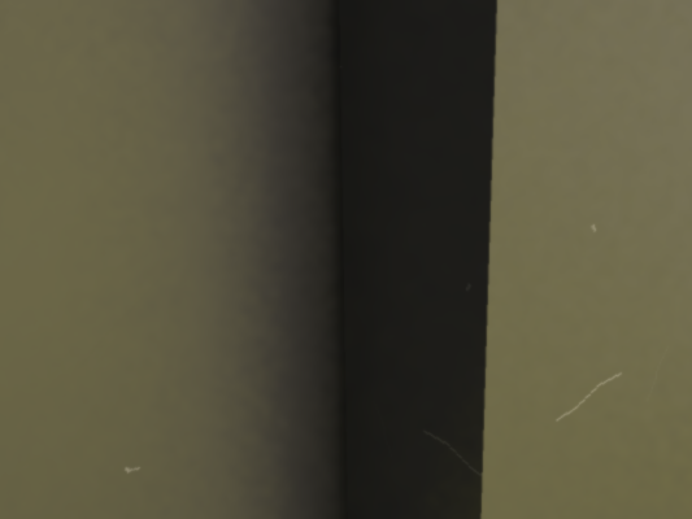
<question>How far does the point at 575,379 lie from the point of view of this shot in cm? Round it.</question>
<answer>36</answer>
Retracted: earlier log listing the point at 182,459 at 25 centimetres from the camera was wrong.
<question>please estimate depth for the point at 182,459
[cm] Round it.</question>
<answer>35</answer>
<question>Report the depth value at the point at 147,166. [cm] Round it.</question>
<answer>32</answer>
